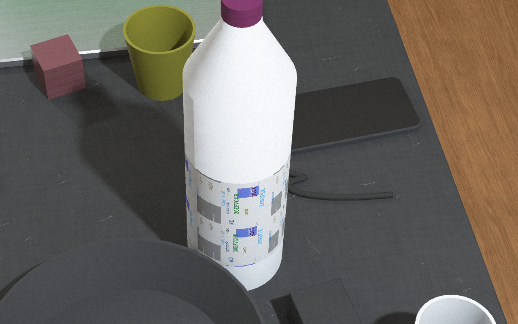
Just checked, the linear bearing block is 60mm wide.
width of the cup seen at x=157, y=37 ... 67mm
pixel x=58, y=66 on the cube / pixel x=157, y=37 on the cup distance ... 109mm
